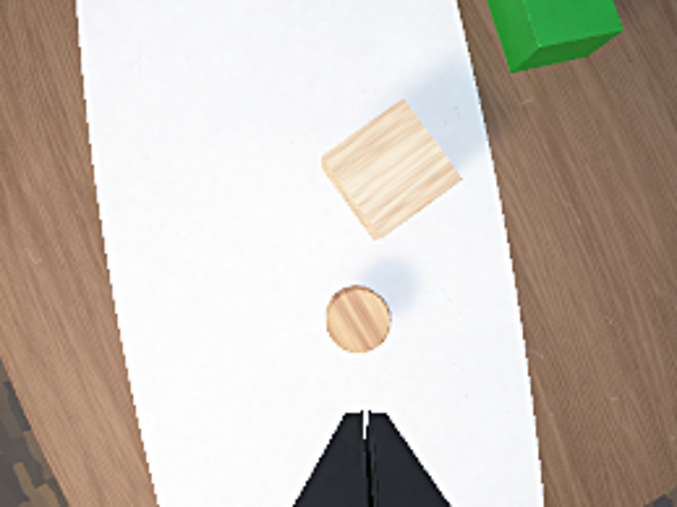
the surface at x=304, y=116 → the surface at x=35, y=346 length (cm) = 19.5
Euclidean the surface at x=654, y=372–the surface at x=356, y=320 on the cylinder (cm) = 18.1
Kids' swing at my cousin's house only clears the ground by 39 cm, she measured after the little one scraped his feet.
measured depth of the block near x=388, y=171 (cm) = 28.8
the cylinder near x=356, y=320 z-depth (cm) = 30.8
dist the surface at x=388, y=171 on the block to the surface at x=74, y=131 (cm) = 17.4
